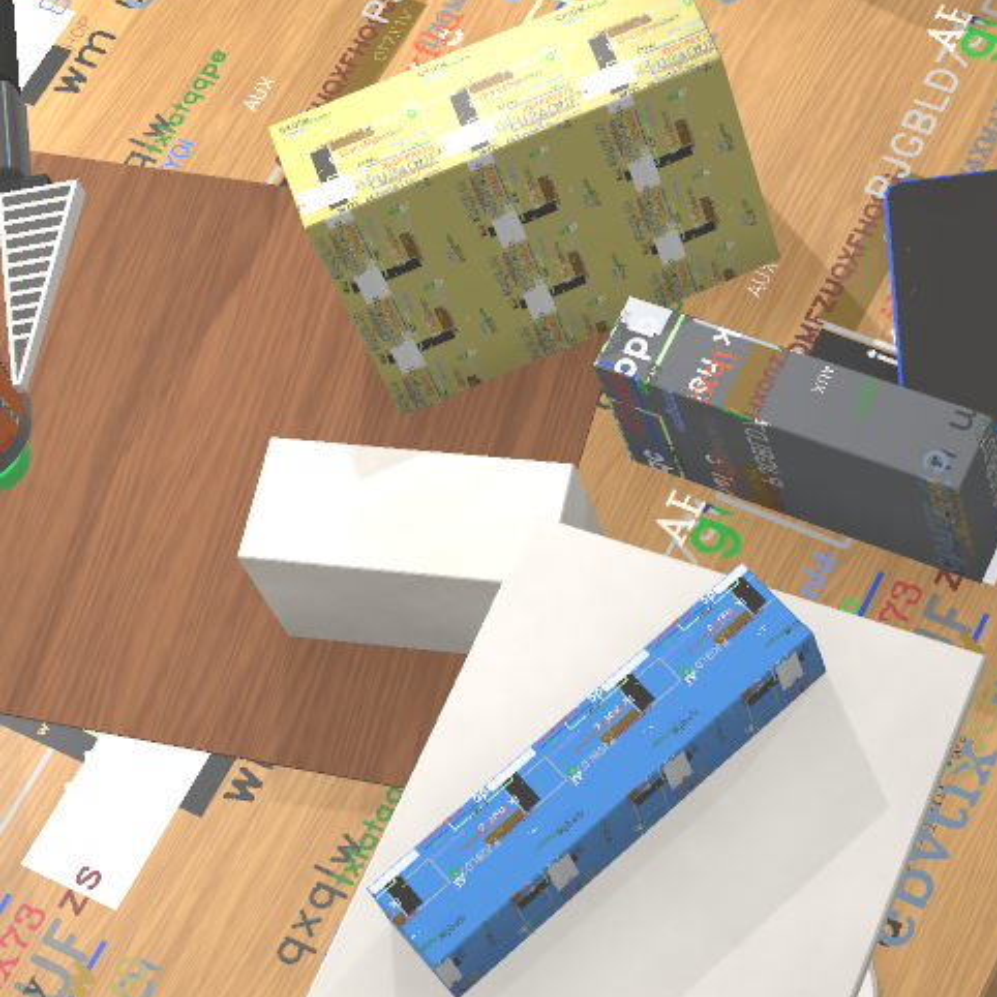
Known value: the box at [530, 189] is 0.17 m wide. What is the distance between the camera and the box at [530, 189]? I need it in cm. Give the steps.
True size = 17.0 cm (given)
Edge pixels: (330, 273), (736, 107)
Apparent size = √((736 - 330)² + (273 - 107)²) = 439 px
Focal length ≈ 3330 px
Distance from the camera = focal length · true size / apparent size = 3330 · 17.0 / 439 = 129.0 cm
